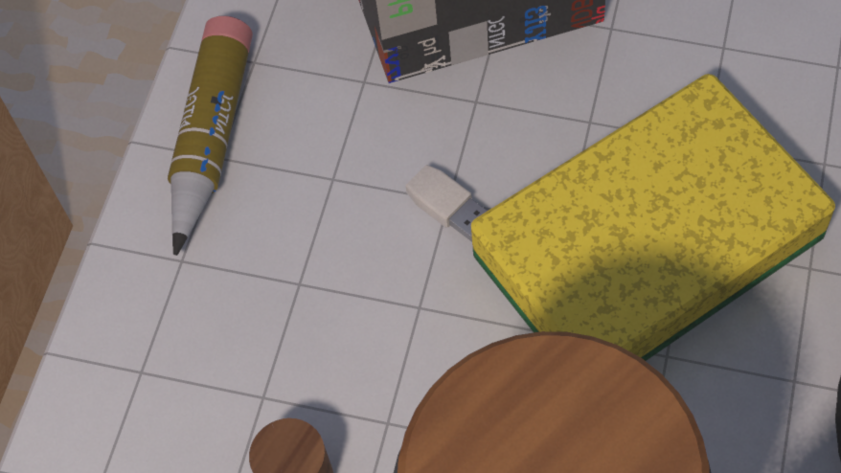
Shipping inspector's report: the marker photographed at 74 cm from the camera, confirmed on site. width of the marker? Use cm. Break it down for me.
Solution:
Distance: about 74.0 cm (your figure)
Opposite edges: (179, 130), (227, 142)
Span in the image = sqrt((227 - 179)^2 + (142 - 130)^2) = 49 px
Focal length: about 1510 px
Actual span = distance * span in the image / focal length = 74.0 * 49 / 1510 = 2.4 cm
